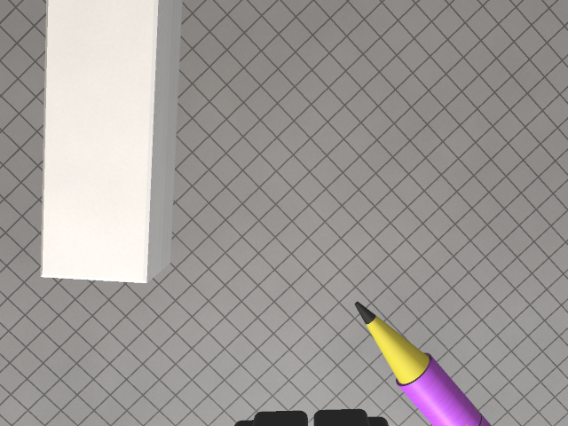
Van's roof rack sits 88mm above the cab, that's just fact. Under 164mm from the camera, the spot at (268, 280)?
no
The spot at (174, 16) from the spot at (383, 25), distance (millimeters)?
79mm
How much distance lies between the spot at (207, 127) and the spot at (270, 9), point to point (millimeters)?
51mm
